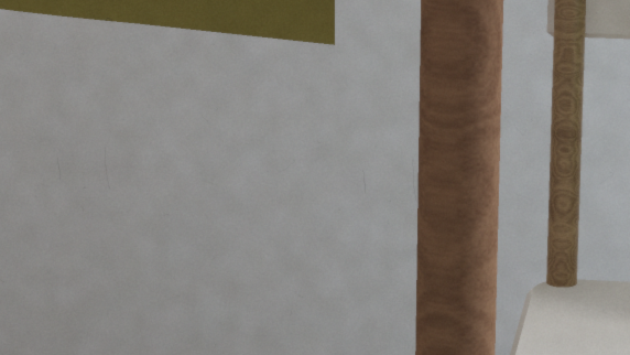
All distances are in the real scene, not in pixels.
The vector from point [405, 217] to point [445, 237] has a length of 98 inches.
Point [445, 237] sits 33 inches from the camera.
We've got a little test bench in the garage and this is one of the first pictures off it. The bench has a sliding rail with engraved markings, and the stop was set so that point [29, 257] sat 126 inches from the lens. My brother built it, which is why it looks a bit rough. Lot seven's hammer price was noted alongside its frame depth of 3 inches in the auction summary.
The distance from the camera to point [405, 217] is 123 inches.
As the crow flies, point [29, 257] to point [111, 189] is 5 inches.
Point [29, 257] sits 126 inches from the camera.
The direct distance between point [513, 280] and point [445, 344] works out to 92 inches.
